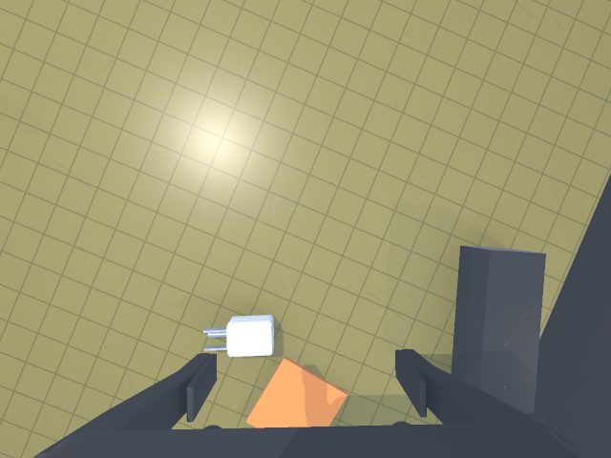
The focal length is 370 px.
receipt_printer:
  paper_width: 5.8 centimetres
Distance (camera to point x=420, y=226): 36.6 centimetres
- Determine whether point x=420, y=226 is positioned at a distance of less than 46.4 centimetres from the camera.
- yes
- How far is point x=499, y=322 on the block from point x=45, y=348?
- 42.5 centimetres
